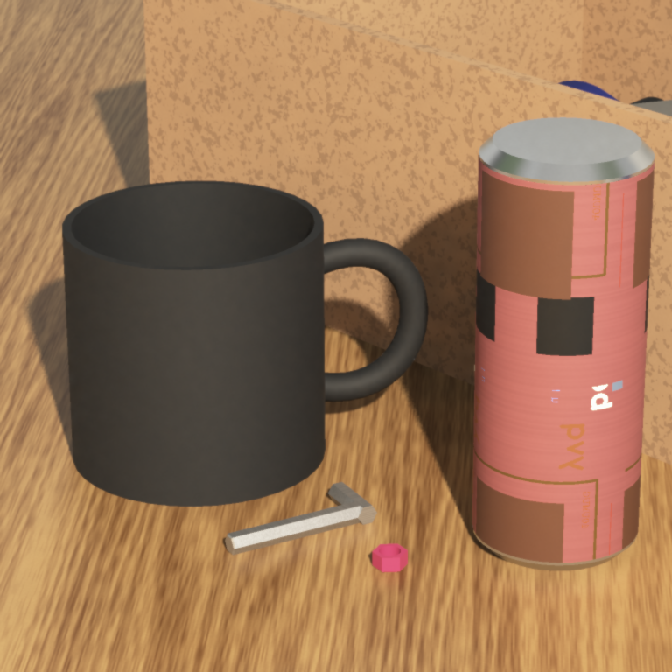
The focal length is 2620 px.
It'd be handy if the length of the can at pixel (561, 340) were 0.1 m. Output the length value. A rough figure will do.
0.14 m, roughly.
